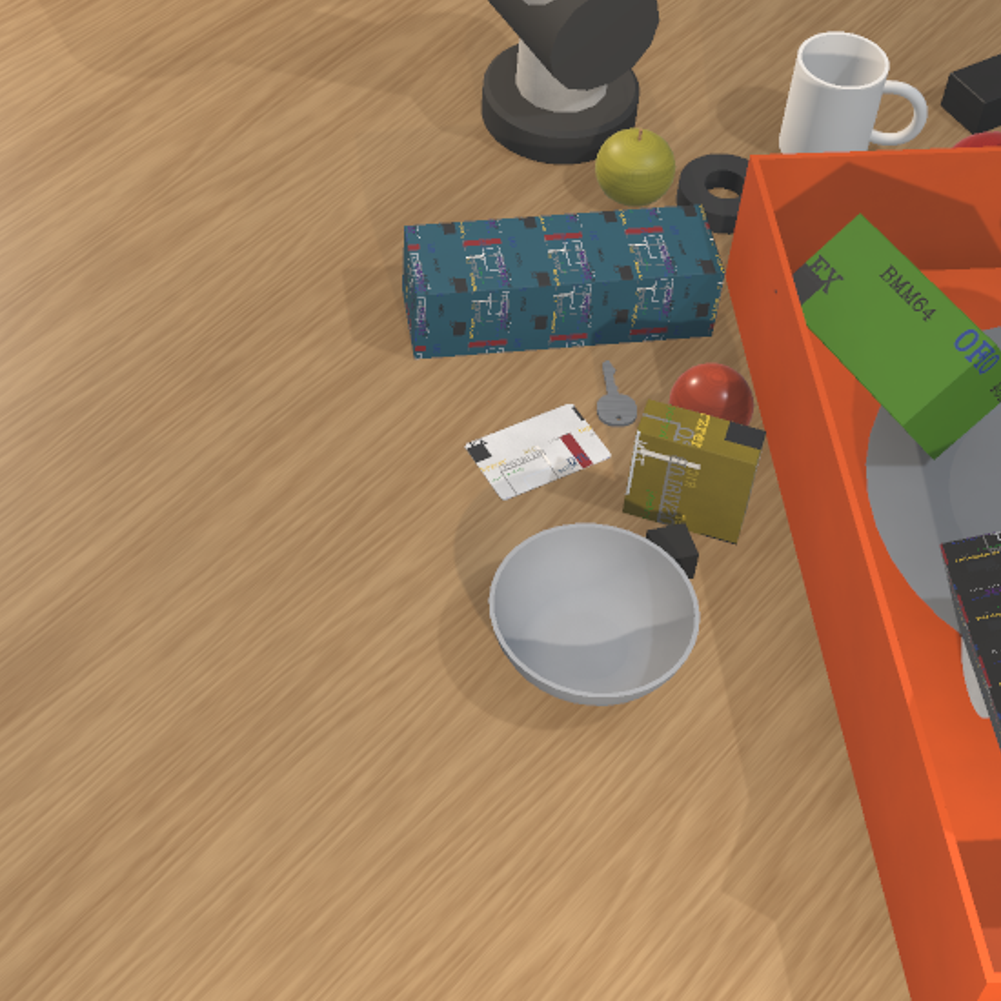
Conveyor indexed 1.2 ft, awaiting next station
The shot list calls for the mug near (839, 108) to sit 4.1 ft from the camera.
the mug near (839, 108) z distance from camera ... 4.8 ft
